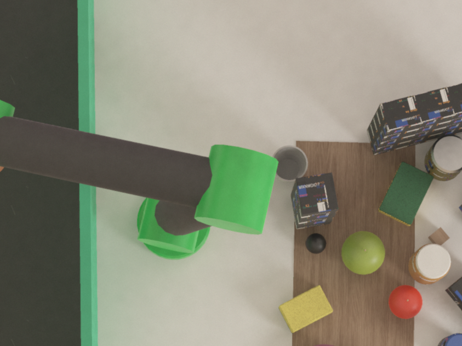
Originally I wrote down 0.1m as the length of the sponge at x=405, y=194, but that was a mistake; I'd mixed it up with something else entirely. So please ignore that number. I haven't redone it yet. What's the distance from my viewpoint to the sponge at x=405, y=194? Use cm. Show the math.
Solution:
Actual span ≈ 10.8 cm
Edge pixels: (393, 218), (418, 168)
Span in pixels = sqrt((418 - 393)^2 + (218 - 168)^2) = 56 px
Focal length ≈ 1650 px
Depth = focal length * actual span / span in pixels = 1650 * 10.8 / 56 = 318.2 cm
